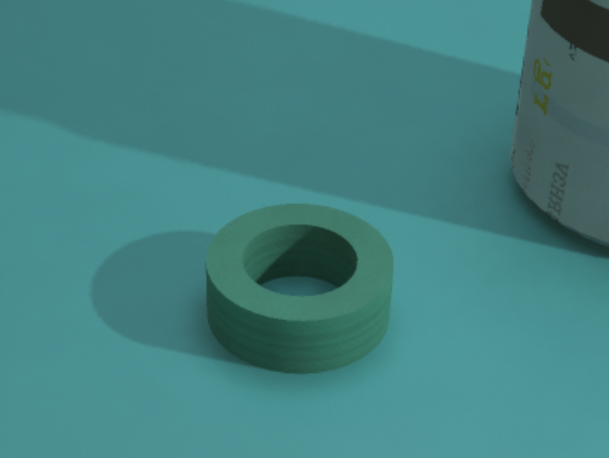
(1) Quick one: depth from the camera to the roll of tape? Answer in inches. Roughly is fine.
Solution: 15 inches
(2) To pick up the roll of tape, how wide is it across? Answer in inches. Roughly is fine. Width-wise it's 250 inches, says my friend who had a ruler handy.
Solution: I think there's been a mix-up: it looks like 2 inches, not 250 inches.
